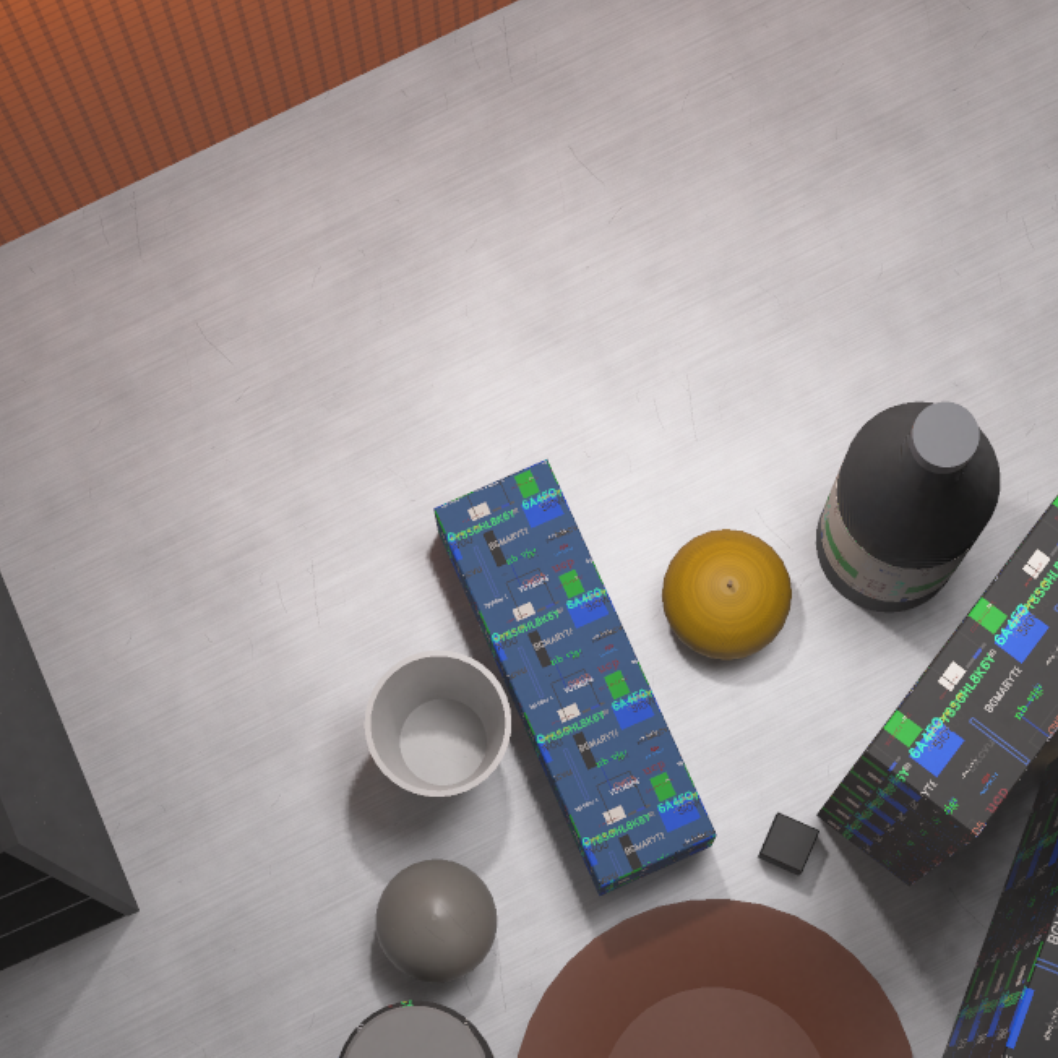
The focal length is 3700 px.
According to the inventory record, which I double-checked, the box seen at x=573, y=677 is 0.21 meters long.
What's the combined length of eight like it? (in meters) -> That comes to 1.68 meters.
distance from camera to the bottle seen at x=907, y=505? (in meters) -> The depth is 1.71 meters.
